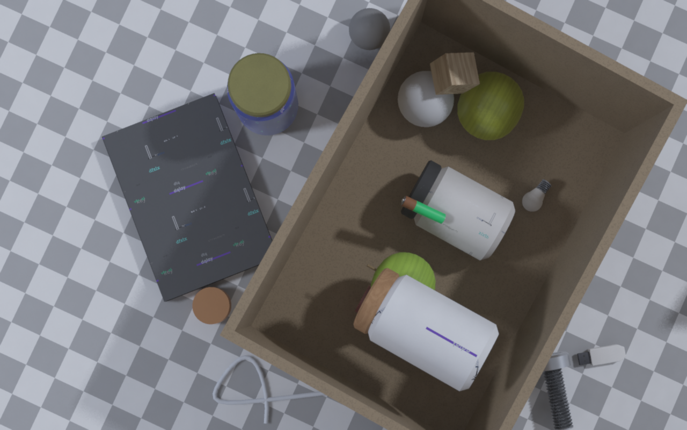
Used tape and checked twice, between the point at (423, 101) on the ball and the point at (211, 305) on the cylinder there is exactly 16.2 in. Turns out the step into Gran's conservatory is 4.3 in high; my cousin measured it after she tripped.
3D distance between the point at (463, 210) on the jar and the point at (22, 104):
25.9 in
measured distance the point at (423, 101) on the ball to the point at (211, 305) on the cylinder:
16.2 in
